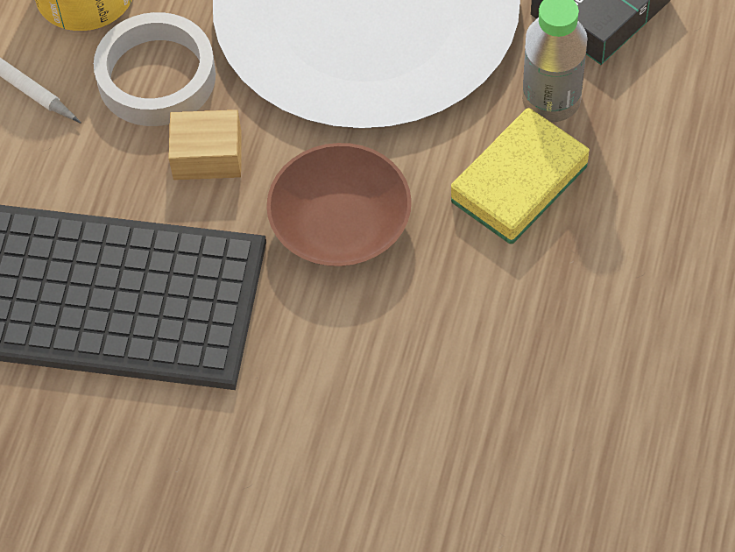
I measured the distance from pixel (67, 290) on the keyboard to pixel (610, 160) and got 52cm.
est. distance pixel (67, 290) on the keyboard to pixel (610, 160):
52cm
